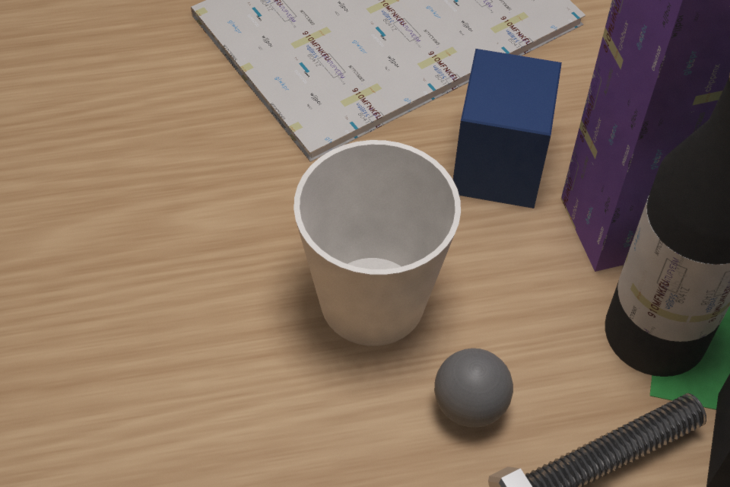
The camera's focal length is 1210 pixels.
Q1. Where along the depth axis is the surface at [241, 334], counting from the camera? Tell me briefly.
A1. The surface at [241, 334] sits about 69.7 cm away.

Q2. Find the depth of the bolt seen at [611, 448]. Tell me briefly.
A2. About 63.4 cm from the camera.

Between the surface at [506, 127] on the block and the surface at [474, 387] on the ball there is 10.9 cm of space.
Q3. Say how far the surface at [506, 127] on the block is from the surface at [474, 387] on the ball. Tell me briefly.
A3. Straight line: 10.9 cm.

